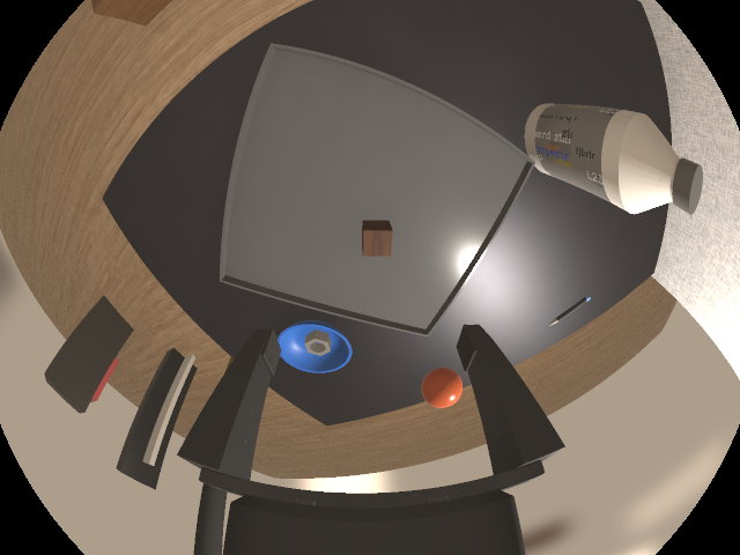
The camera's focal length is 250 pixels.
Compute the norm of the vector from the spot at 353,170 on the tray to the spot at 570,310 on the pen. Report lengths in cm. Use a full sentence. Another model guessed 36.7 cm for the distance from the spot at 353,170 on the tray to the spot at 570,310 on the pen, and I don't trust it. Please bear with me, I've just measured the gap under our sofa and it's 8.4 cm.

Between the spot at 353,170 on the tray and the spot at 570,310 on the pen, the distance is 35 cm.

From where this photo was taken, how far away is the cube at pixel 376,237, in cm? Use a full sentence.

The camera is separated from the cube at pixel 376,237 by 18.2 cm.

